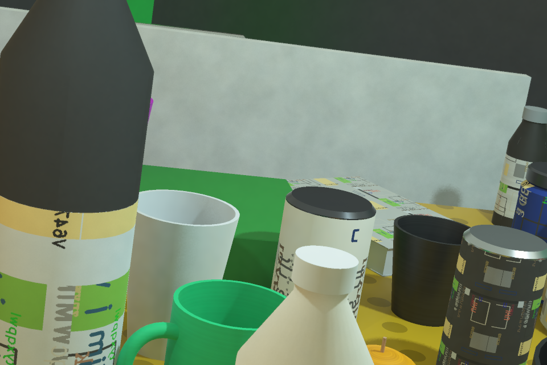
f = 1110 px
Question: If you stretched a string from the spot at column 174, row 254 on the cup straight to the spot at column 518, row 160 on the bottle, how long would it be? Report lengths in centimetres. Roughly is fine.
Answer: 60cm.

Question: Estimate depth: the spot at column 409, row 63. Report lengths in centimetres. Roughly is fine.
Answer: 148cm.

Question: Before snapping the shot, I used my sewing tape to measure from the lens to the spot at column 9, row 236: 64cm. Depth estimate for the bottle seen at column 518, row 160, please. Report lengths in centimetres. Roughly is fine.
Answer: 128cm.

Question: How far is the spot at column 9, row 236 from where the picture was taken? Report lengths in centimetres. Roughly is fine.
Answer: 64cm.

